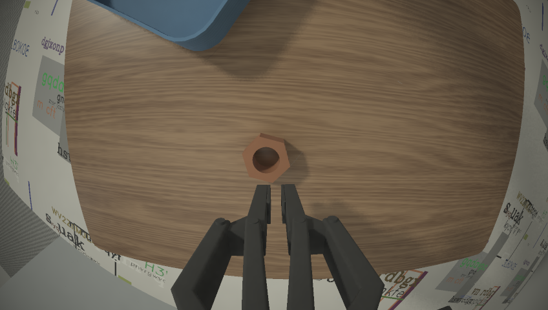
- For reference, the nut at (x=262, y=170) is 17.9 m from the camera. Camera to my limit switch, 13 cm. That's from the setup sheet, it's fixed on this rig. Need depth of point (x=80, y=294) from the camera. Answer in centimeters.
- 33.2 cm.
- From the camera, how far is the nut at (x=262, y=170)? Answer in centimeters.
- That 17.9 m doesn't fit this picture. I'd estimate 17.9 cm.
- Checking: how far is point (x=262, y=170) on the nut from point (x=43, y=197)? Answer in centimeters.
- 32.6 cm.
